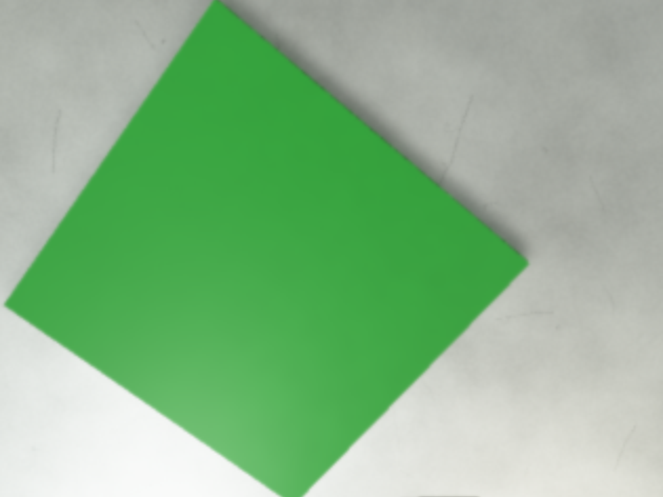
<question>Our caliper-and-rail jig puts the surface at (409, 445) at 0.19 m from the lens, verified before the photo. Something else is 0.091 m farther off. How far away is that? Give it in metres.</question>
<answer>0.281 m</answer>
